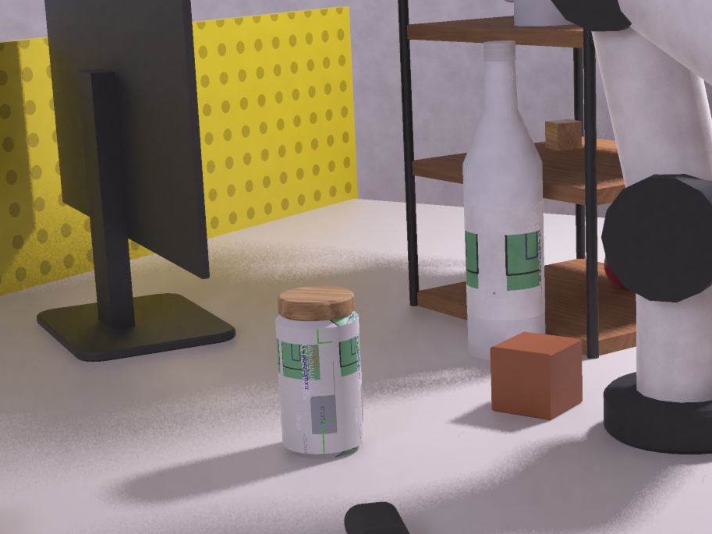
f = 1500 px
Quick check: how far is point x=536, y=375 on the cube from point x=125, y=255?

521mm

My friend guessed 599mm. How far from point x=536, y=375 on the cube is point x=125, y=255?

521mm

